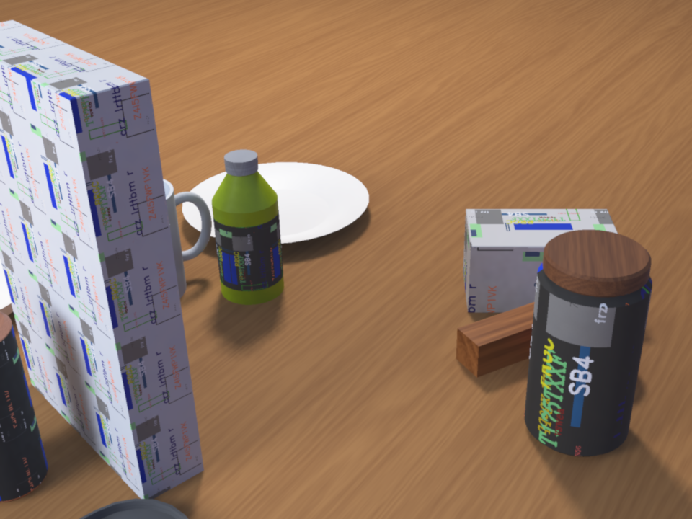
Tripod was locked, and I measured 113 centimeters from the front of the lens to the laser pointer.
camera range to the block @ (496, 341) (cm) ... 73
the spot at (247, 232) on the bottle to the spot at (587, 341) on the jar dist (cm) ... 34
